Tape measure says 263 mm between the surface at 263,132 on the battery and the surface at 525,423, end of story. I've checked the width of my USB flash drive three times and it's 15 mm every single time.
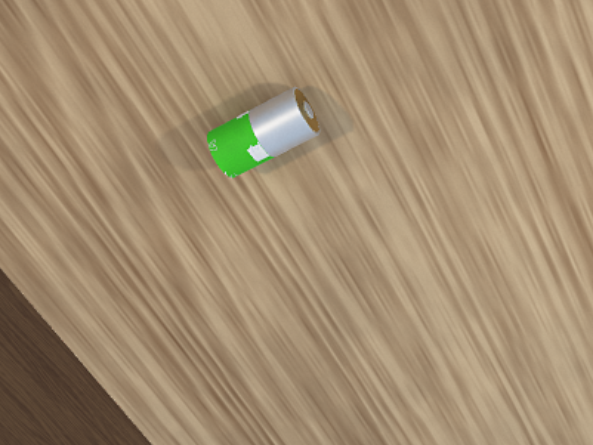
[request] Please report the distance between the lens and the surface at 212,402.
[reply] 535 mm
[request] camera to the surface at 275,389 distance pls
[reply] 526 mm
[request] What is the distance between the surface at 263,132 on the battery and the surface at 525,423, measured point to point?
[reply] 263 mm
